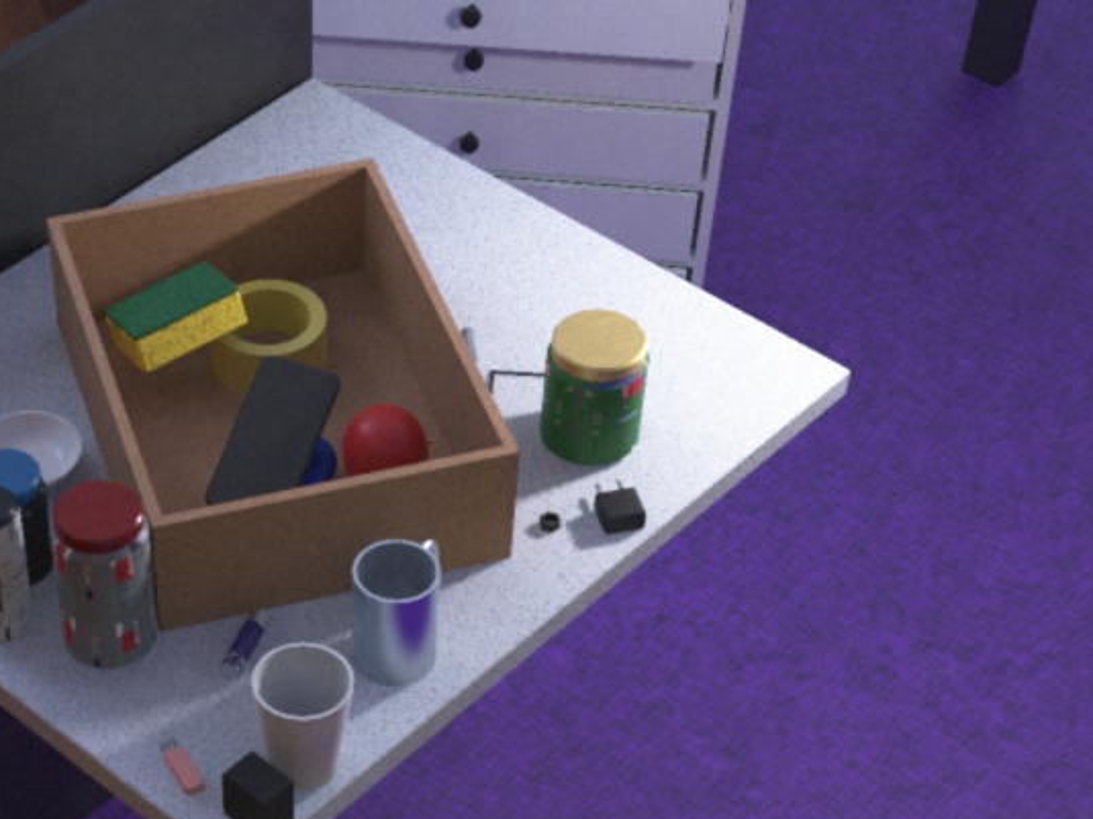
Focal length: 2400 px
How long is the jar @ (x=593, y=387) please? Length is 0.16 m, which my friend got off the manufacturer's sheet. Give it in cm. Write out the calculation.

Real size = 16.0 cm (as stated)
There's nothing to calculate: the length is 16.0 cm.
